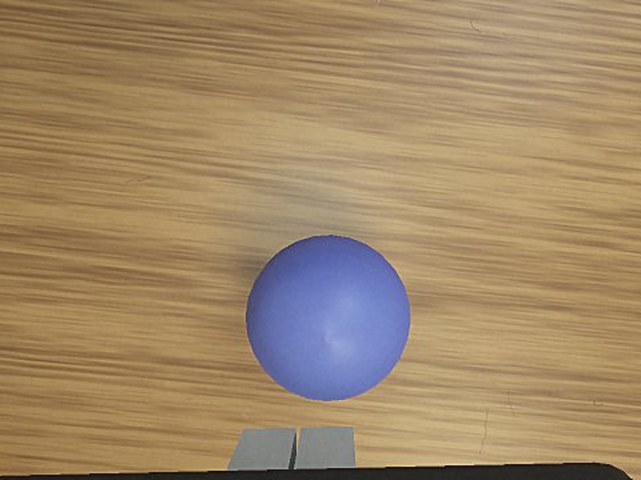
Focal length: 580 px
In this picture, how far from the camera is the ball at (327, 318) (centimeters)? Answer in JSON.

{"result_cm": 22.5}

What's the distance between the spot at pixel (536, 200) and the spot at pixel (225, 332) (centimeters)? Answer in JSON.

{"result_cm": 17.5}

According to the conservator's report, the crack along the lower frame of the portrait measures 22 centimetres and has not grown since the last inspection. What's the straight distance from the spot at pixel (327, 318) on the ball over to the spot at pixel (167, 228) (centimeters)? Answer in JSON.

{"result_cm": 11.3}

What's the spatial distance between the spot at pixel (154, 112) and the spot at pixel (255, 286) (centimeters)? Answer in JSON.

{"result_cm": 10.7}

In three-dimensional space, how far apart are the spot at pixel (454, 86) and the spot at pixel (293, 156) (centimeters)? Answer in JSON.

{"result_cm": 8.9}

